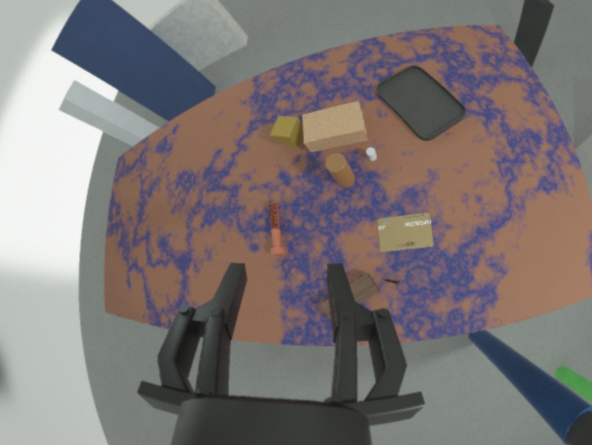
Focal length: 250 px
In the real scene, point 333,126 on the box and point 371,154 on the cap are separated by 8.3 centimetres, point to point.
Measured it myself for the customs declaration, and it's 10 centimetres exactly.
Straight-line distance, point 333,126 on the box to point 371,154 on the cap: 10 centimetres.
